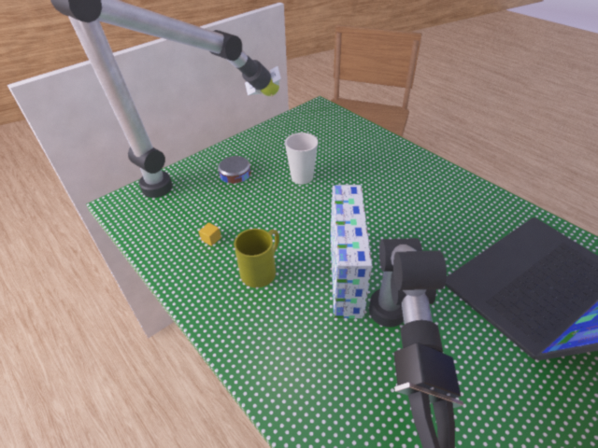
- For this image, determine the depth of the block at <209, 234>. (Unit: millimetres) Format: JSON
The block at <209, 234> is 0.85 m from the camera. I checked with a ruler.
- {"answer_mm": 850}
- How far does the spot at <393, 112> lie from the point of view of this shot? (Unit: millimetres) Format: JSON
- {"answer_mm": 2033}
